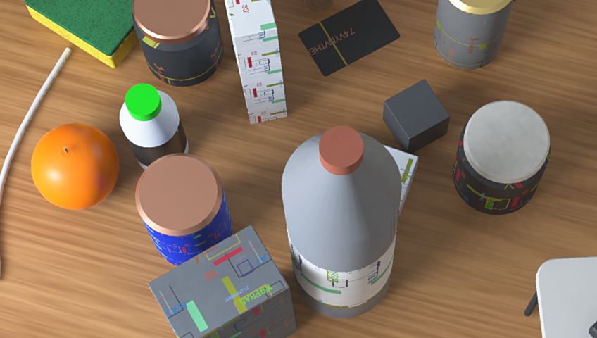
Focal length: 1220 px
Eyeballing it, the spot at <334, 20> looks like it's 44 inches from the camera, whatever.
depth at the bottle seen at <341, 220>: 33.9 inches
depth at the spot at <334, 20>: 47.2 inches
